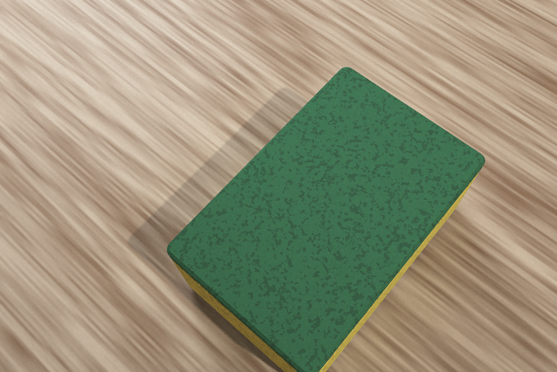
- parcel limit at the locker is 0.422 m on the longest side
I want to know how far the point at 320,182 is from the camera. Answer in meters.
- Around 0.186 m.
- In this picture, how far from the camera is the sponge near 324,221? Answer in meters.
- Around 0.18 m.
